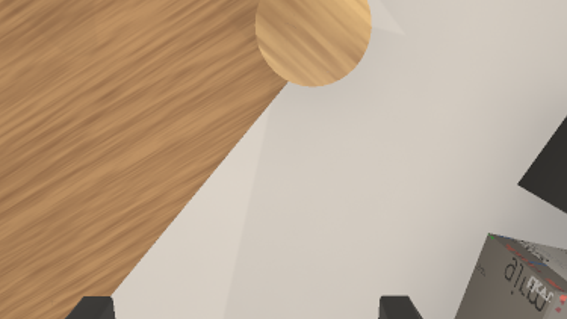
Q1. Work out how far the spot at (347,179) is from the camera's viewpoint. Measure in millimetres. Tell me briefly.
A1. The scene depth at the spot at (347,179) is 164 mm.

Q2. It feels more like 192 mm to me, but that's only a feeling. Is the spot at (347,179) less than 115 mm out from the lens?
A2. No.

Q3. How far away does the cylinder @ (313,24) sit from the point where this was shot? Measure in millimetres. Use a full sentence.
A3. Seen from the camera, the cylinder @ (313,24) lies at a depth of 129 mm.

